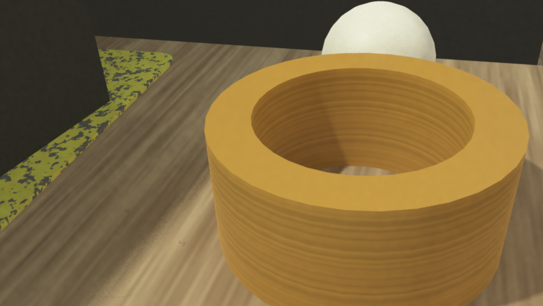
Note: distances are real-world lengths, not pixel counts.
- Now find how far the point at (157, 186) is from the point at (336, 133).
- 8.2 centimetres.
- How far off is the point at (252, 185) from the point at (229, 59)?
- 21.6 centimetres.
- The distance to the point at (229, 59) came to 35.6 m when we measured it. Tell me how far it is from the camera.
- It looks closer to 35.6 centimetres, so I'd double-check that 35.6 m.
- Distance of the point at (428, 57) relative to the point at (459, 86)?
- 5.7 centimetres.
